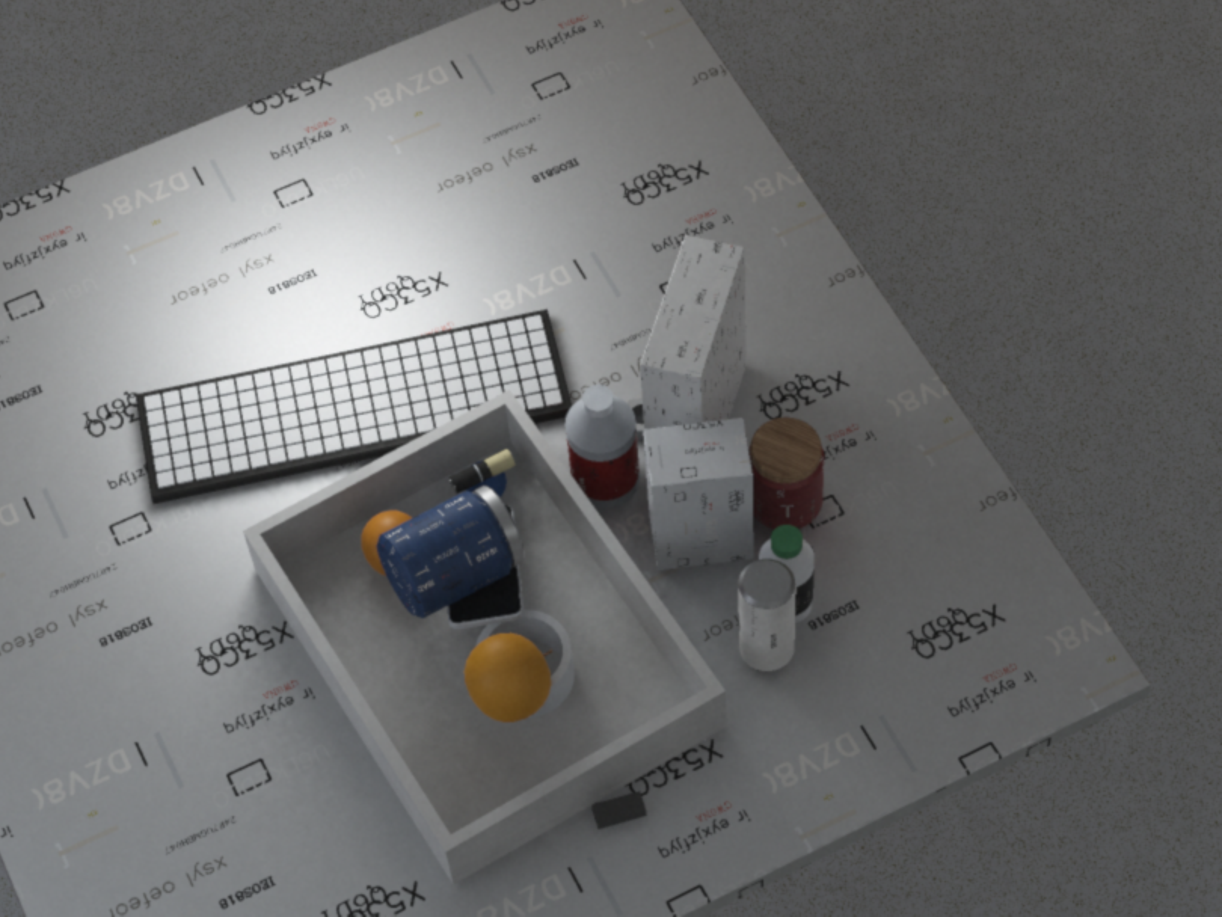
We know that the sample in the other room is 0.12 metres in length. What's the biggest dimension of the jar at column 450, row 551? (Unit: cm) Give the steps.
Distance ~ 265.4 cm
Edges: (391, 581), (512, 519)
Size in the image = sqrt((512 - 391)**2 + (581 - 519)**2) = 136 px
Focal length ~ 2800 px
Physical size = distance * size in the image / focal length = 265.4 * 136 / 2800 = 12.9 cm
